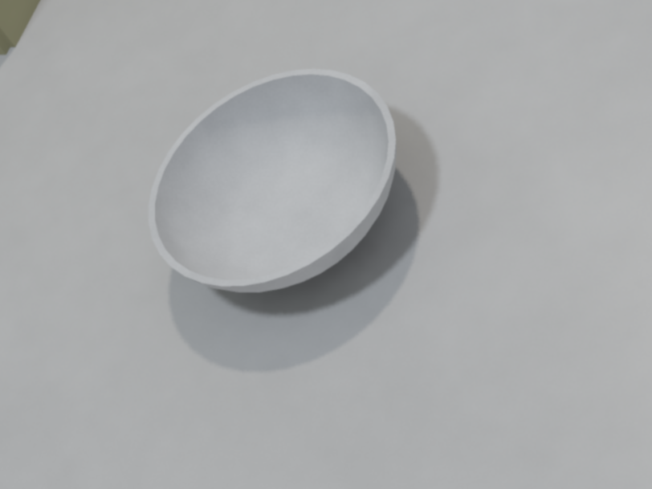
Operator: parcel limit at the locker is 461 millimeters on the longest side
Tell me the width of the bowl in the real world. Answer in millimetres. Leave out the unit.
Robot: 108
